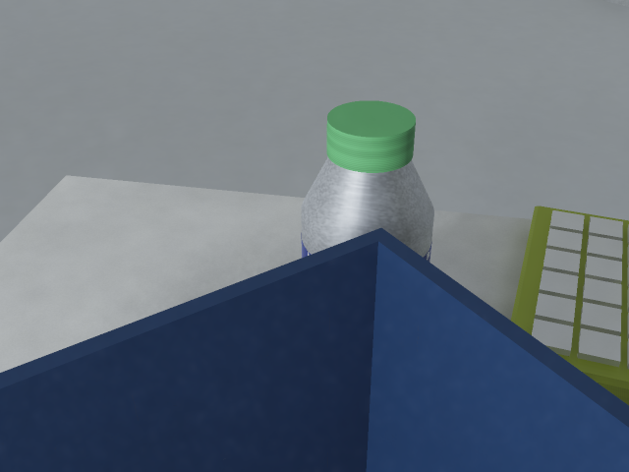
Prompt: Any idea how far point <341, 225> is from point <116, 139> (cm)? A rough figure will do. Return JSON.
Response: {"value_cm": 194}

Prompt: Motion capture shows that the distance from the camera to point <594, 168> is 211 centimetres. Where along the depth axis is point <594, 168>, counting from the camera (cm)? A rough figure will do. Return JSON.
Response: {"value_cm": 211}

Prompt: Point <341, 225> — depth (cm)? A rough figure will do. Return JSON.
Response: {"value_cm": 28}

